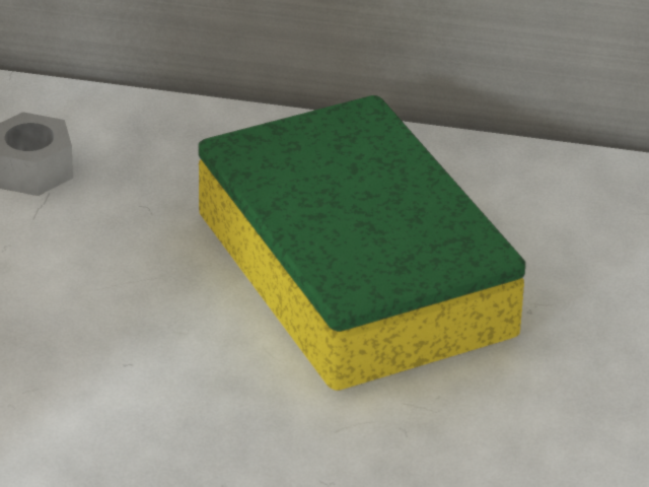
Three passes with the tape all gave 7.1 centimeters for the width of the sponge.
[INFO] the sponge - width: 7.1 centimeters
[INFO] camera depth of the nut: 87.4 centimeters
